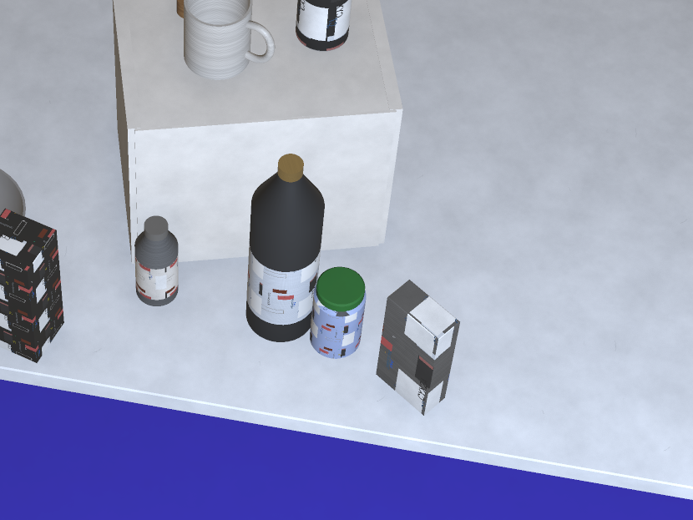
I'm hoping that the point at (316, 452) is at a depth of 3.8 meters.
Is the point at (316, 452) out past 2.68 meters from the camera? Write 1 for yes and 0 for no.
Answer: 1
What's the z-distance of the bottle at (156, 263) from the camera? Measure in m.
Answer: about 2.5 meters
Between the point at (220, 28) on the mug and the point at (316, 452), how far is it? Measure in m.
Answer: about 1.07 meters
